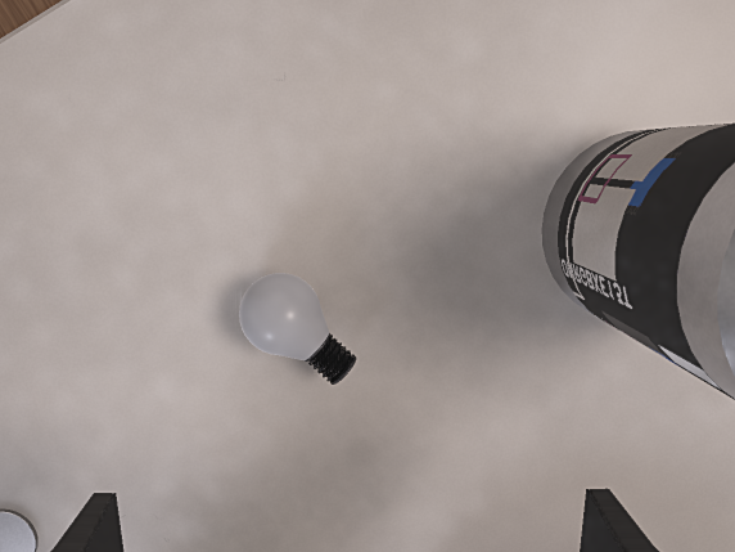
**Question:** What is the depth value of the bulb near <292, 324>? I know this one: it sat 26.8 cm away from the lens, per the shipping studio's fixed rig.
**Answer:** 26.8 cm

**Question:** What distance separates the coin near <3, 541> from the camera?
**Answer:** 30.9 cm

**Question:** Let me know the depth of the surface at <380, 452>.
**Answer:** 31.6 cm

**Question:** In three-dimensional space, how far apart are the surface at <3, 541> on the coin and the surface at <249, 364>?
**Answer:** 14.4 cm

